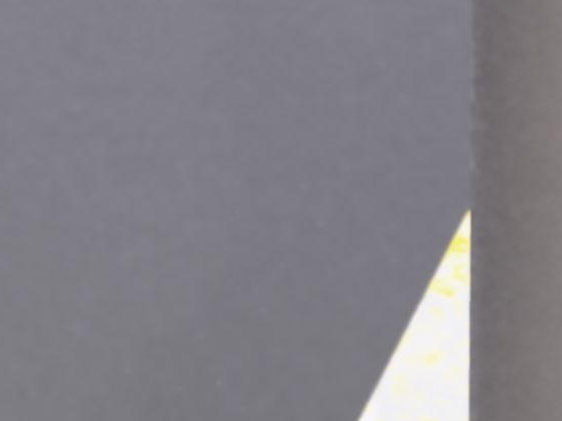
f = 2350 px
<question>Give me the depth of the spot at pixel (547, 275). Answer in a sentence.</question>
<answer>It's 50.5 centimeters away.</answer>
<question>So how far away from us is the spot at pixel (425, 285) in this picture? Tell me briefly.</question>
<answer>Estimated at 260.7 centimeters.</answer>
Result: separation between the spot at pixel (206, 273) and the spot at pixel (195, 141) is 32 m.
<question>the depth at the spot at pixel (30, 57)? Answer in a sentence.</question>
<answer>It's 304.4 centimeters away.</answer>
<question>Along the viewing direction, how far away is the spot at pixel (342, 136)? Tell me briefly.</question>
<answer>Depth: 290.8 centimeters.</answer>
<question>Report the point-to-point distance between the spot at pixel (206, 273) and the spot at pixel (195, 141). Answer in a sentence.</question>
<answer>It looks closer to 31.5 centimeters, so I'd double-check that 32 m.</answer>
